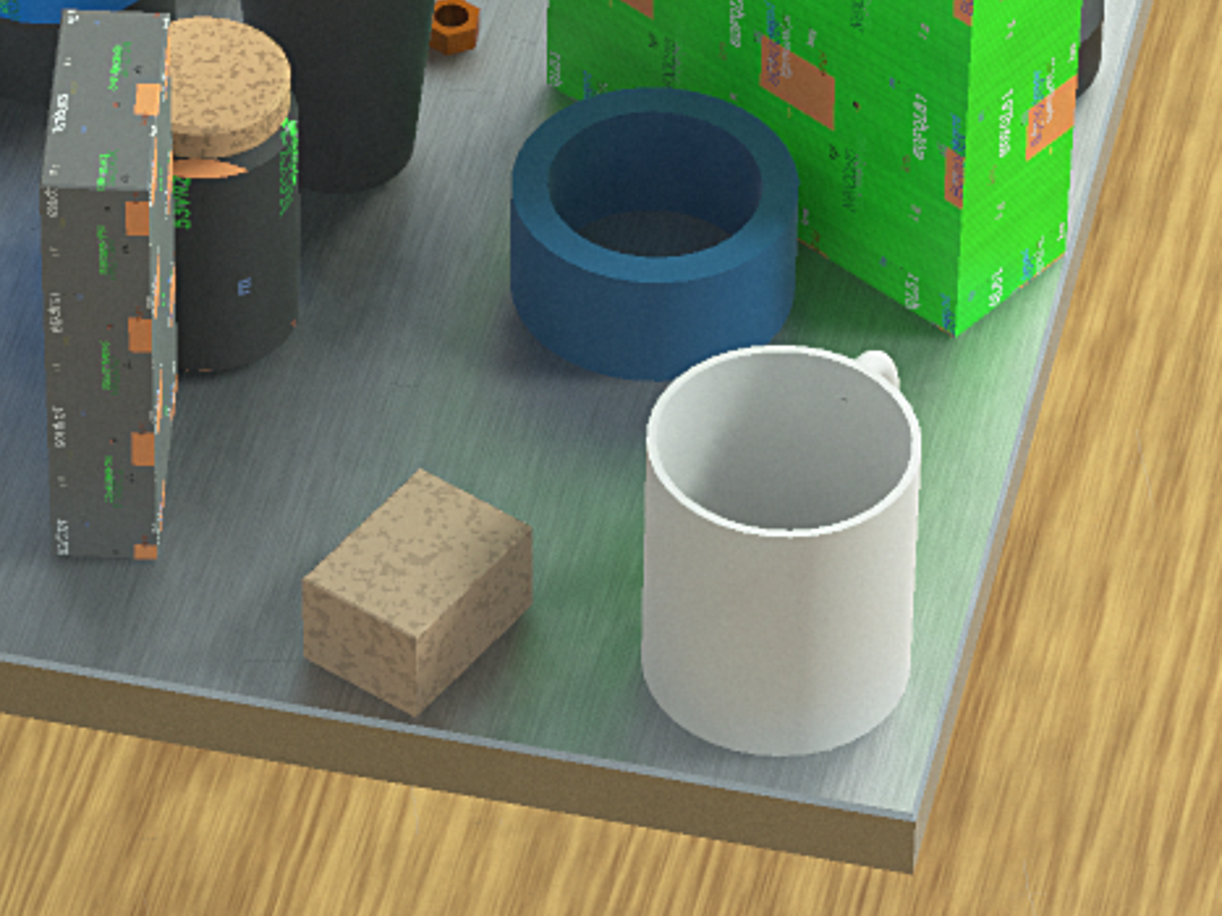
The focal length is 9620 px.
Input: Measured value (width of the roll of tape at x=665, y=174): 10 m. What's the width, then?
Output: That 10 m doesn't fit this picture. I'd estimate 10 cm.
